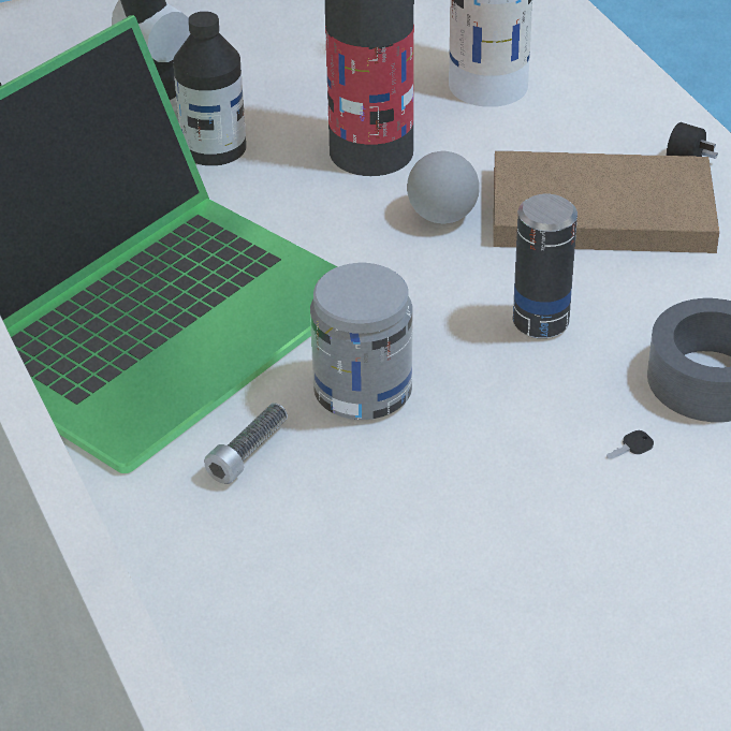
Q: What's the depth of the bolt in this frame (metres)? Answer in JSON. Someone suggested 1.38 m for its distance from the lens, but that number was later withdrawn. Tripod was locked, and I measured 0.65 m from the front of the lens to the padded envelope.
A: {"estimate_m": 1.55}
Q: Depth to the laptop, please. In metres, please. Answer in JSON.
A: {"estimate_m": 1.76}
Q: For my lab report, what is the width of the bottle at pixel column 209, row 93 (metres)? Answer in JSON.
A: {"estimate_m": 0.07}
